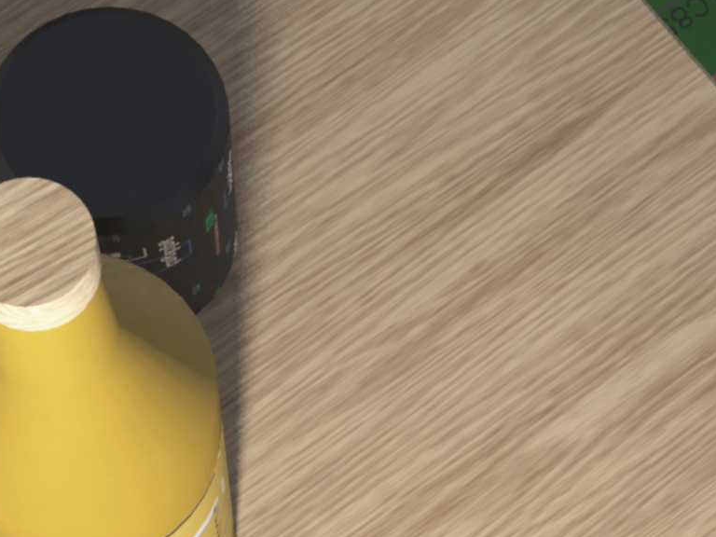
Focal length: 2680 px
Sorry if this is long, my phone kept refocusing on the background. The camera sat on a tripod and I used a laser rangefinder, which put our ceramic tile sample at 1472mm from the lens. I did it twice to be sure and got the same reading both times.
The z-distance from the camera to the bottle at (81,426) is 648mm.
